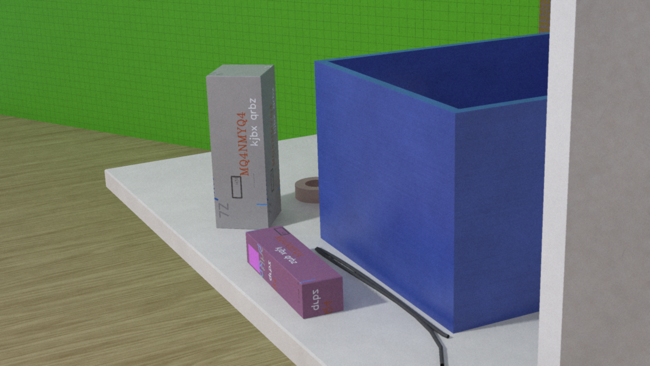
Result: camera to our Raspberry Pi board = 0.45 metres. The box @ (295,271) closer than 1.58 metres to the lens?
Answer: yes
